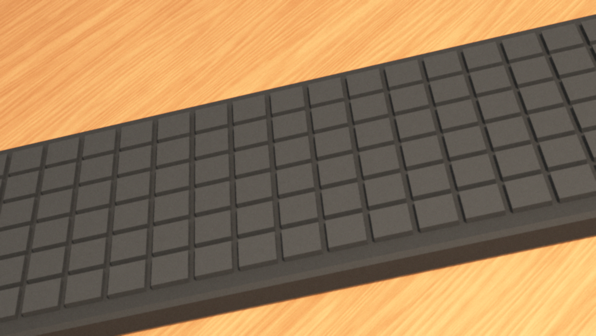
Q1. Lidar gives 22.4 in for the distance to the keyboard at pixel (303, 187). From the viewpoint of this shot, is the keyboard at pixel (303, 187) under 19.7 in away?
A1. no

